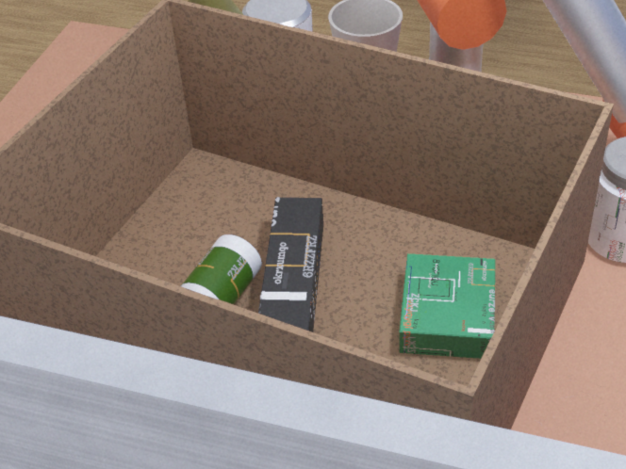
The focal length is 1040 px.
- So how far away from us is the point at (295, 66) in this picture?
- 35.4 inches.
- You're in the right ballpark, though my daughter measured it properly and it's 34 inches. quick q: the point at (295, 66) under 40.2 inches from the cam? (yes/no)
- Yes.
